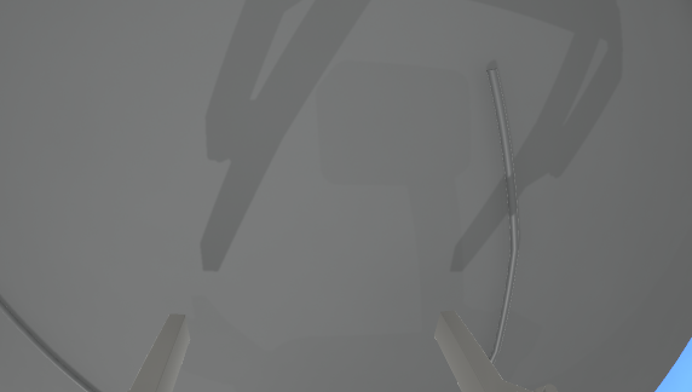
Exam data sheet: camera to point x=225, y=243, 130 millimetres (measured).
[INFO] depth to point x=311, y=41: 113 millimetres
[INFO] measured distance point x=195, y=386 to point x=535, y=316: 187 millimetres
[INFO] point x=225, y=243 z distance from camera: 130 millimetres
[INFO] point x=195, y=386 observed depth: 151 millimetres
